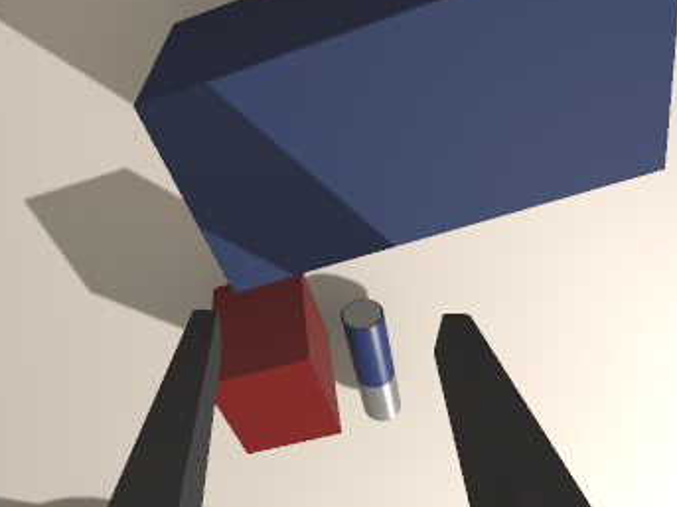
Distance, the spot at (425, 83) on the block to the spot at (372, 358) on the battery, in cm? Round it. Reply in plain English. Taking depth into account, the spot at (425, 83) on the block and the spot at (372, 358) on the battery are 15 centimeters apart.
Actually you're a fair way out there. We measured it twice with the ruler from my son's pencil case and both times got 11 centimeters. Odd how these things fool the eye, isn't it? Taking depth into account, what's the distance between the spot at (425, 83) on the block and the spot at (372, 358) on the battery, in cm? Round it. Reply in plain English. Going straight from the spot at (425, 83) on the block to the spot at (372, 358) on the battery covers 11 centimeters.
